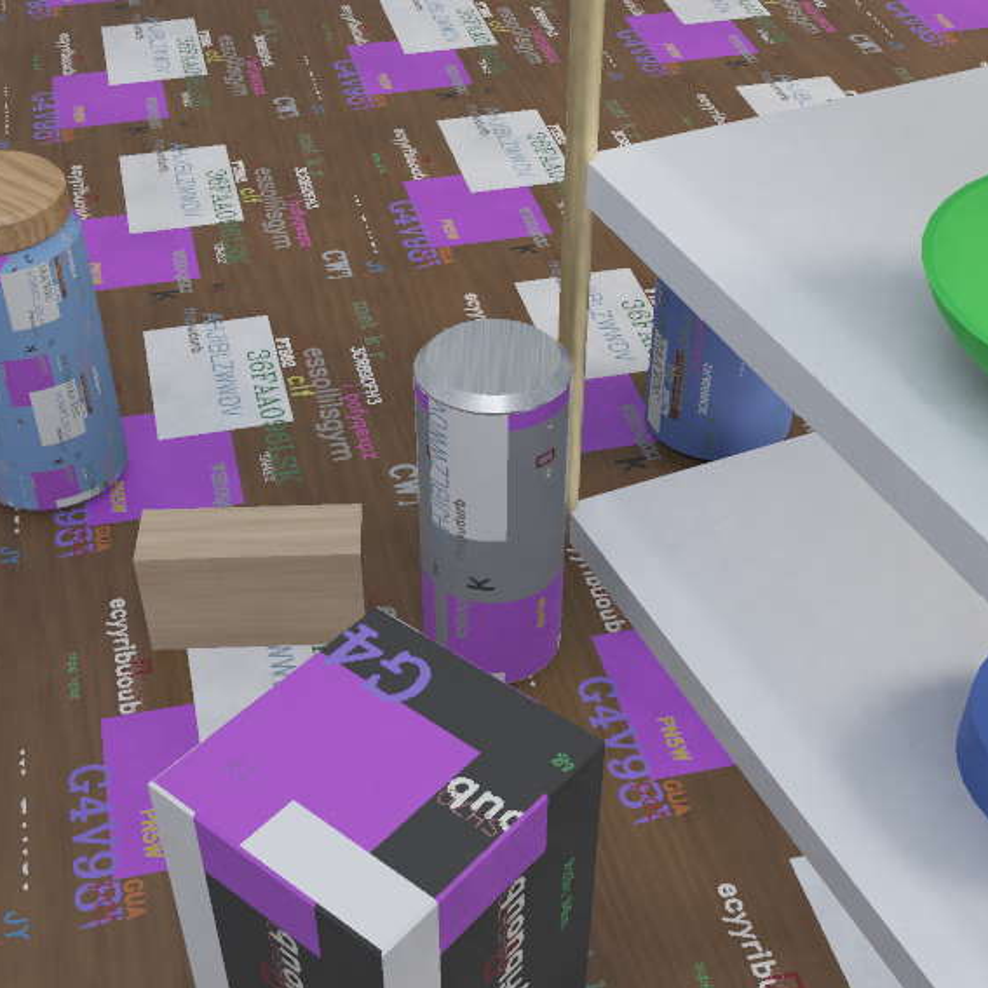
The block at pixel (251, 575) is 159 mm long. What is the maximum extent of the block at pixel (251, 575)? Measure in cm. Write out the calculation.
Actual size = 15.9 cm (your figure)
There's nothing to calculate: the length is 15.9 cm.
